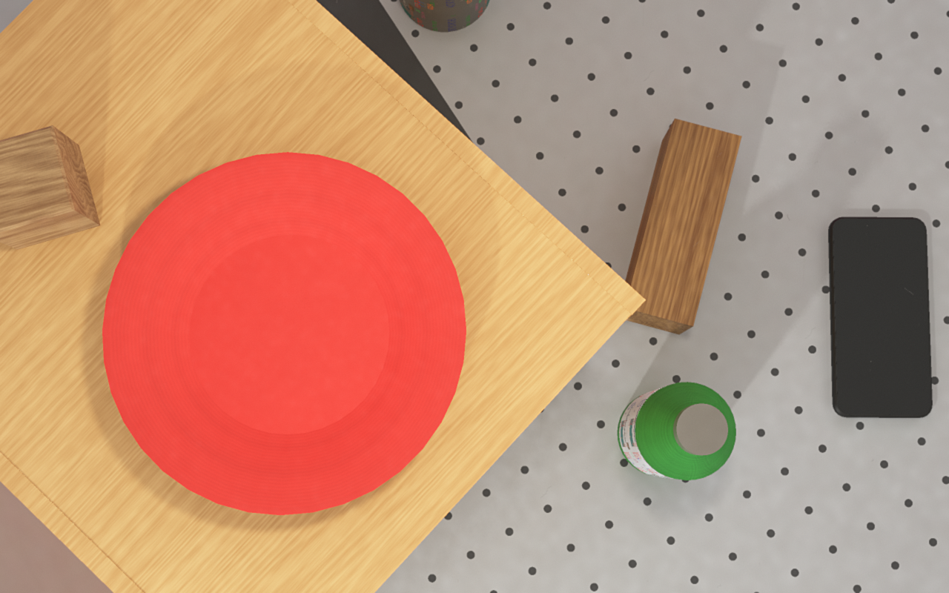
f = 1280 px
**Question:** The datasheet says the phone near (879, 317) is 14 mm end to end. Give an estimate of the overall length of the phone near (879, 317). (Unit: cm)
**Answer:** It looks closer to 14.5 cm, so I'd double-check that 14 mm.

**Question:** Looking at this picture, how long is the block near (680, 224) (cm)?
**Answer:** Approx. 14.4 cm.

